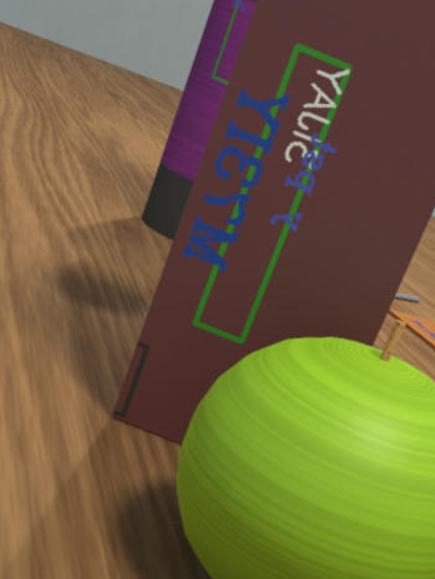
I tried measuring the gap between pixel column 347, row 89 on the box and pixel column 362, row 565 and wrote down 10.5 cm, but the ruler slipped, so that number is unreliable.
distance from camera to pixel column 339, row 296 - 28.9 cm.
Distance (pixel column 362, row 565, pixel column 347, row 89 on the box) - 14.5 cm.
